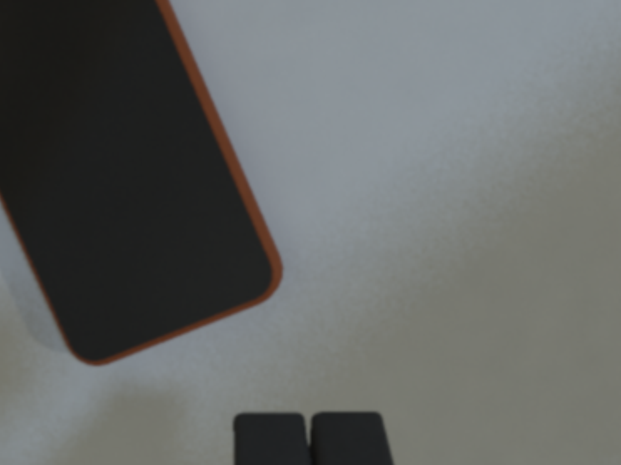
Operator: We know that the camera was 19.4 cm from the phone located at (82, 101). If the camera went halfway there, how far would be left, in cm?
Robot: 9.7 cm
